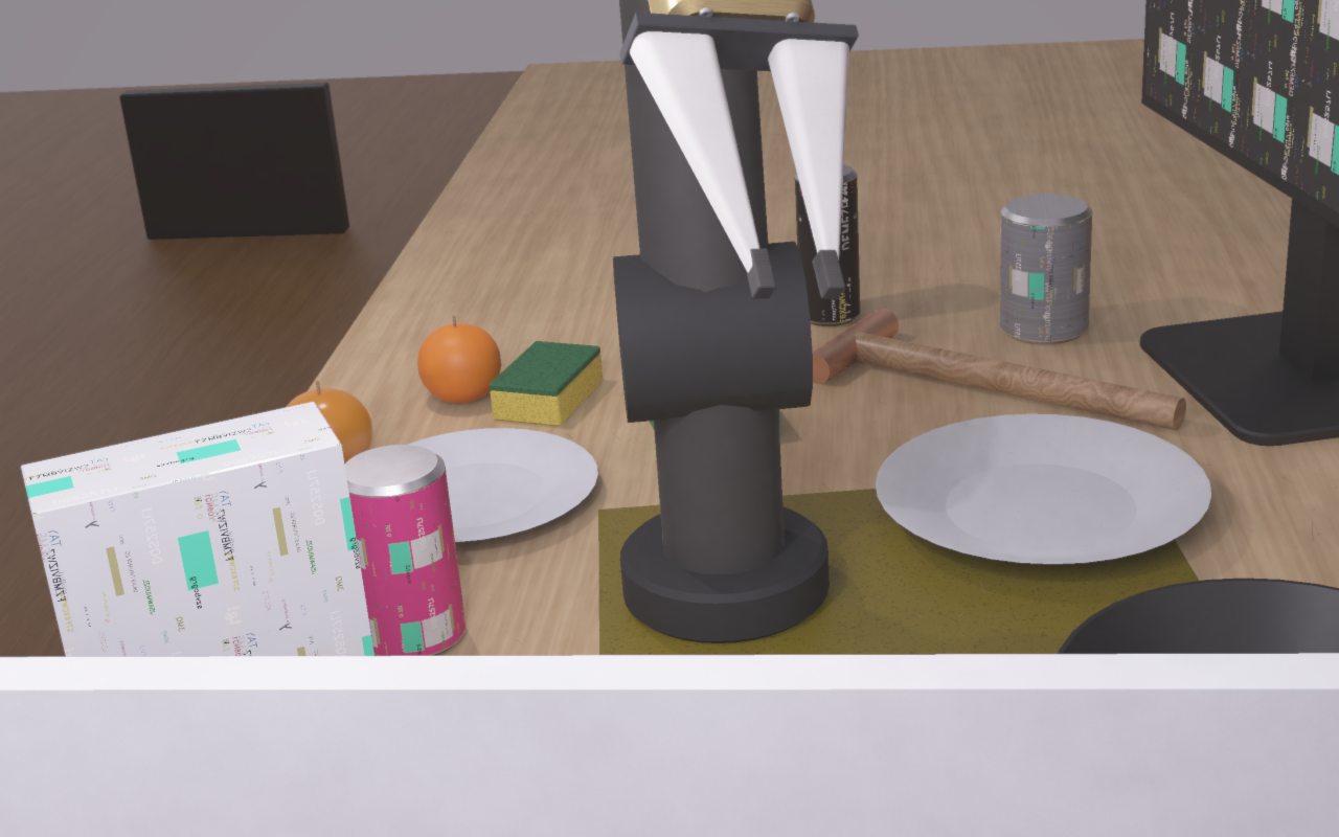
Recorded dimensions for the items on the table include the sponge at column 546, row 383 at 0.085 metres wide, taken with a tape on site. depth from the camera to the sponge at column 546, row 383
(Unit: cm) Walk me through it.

Physical size = 8.5 cm (given)
Edge pixels: (494, 379), (595, 387)
Apparent size = √((595 − 494)² + (387 − 379)²) = 101 px
Focal length ≈ 1820 px
Distance from the camera = focal length × physical size ÷ apparent size = 1820 × 8.5 ÷ 101 = 153.2 cm
